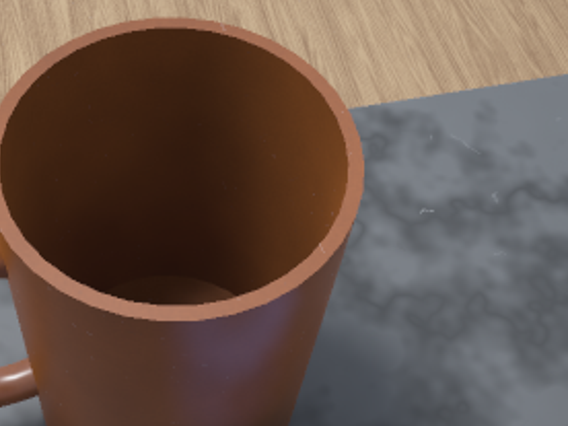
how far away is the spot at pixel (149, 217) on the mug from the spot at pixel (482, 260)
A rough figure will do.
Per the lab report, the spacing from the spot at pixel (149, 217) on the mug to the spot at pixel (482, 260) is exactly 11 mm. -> I think there's been a mix-up: it looks like 11 centimetres, not 11 mm.
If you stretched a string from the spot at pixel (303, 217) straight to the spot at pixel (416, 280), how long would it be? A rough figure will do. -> About 8 centimetres, straight-line.
